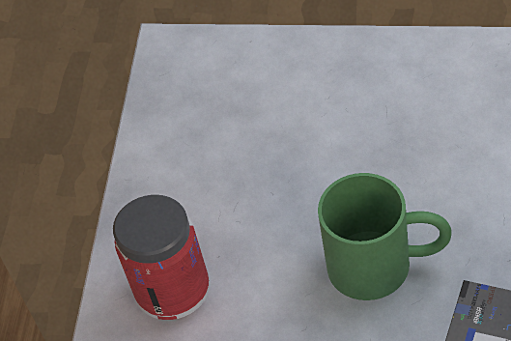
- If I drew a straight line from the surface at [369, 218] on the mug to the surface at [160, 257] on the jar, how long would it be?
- 7.5 inches
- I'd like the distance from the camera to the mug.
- 44 inches
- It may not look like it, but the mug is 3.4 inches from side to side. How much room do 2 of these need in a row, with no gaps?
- 6.8 inches
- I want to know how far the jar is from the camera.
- 40.1 inches
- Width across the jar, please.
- 2.4 inches
